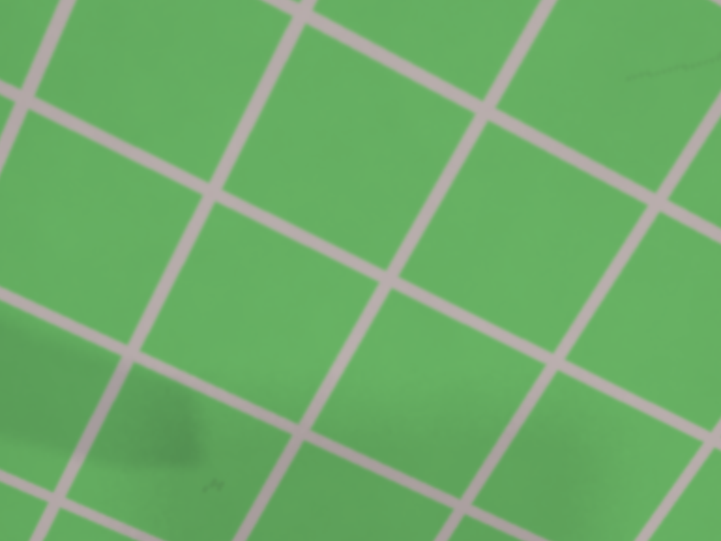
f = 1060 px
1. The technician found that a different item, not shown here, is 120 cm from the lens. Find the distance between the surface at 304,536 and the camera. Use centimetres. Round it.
17 cm from the camera.
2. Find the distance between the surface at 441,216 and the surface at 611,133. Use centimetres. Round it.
Around 3 cm.
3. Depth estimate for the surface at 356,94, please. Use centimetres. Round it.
Somewhere near 14 cm.
